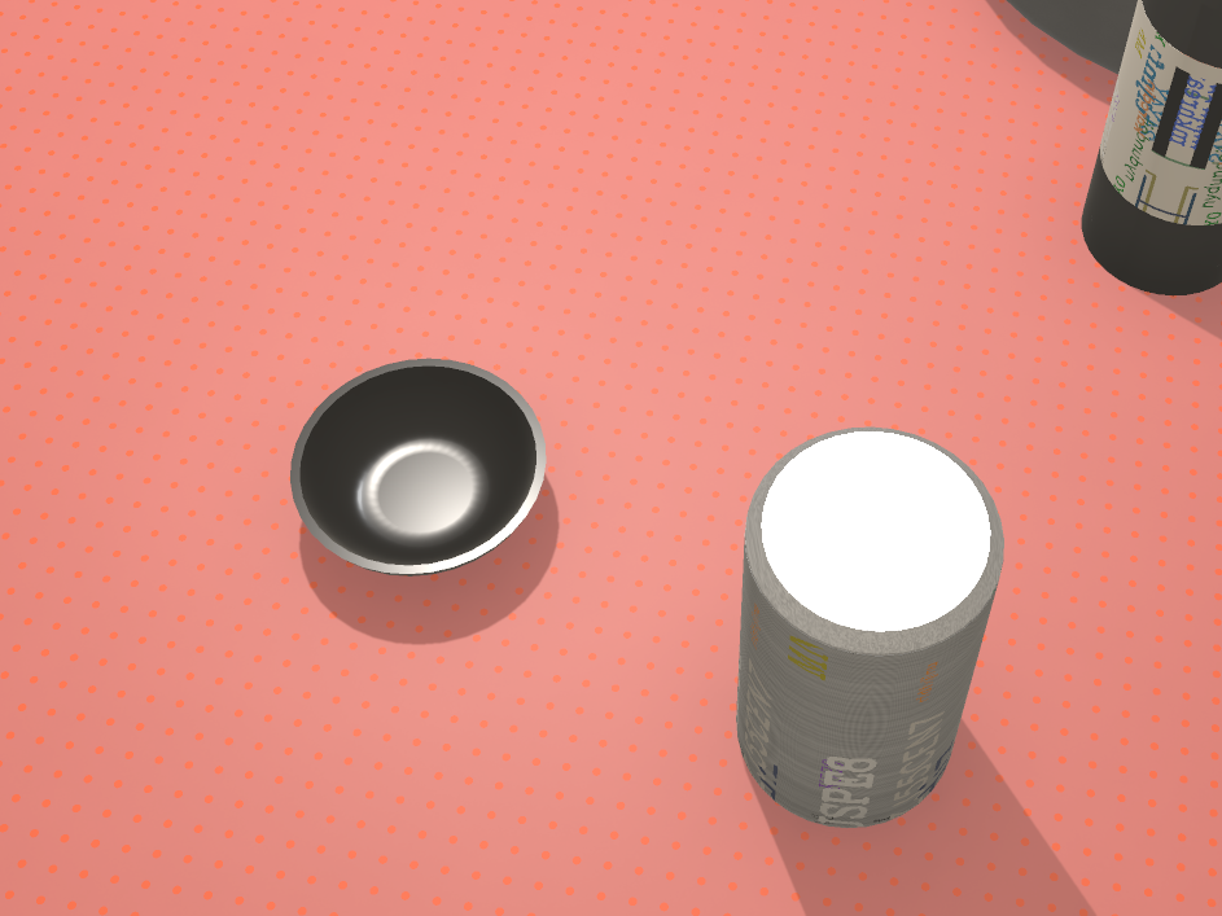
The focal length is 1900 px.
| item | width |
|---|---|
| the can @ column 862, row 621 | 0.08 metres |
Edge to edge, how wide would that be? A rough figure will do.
0.08 metres
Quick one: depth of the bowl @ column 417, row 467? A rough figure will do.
0.79 metres
